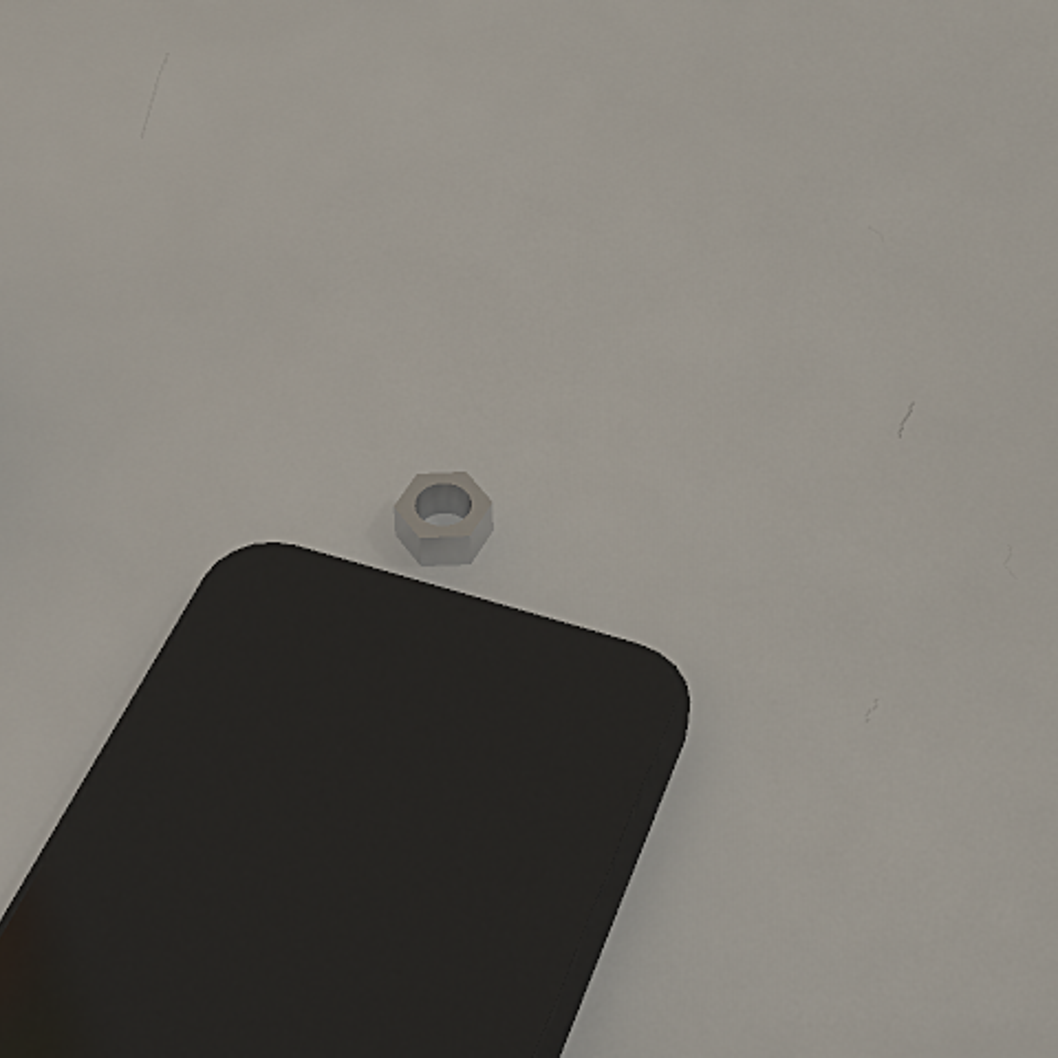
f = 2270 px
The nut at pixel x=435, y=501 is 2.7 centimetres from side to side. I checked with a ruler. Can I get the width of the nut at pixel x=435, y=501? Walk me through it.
Actual size = 2.7 cm, as given
So the width is 2.7 cm.
